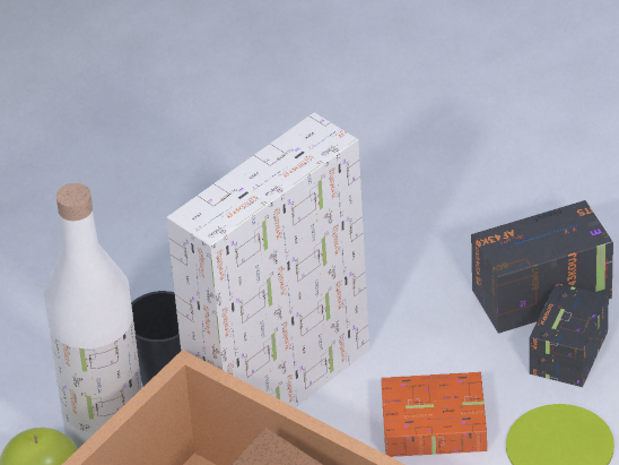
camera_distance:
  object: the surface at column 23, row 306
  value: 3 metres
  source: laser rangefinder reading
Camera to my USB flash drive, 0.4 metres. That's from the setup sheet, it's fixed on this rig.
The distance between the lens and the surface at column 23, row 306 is 3 metres.
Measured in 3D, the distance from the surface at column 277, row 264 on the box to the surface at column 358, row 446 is 0.2 metres.
